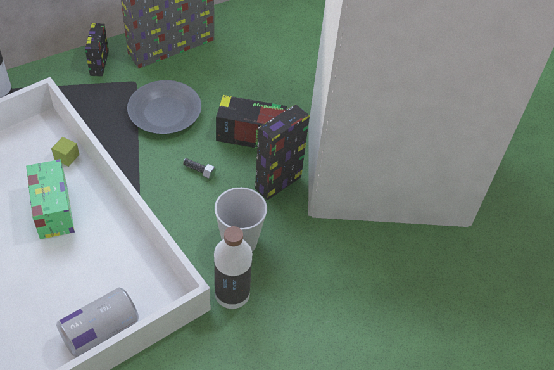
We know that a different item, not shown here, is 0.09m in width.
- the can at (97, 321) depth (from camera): 1.19m
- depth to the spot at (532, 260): 1.4m
